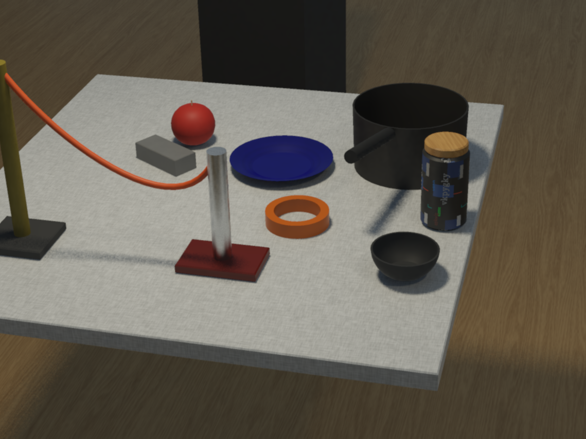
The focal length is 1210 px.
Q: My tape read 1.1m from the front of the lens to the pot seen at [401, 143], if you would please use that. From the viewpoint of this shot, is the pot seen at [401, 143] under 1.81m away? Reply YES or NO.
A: YES
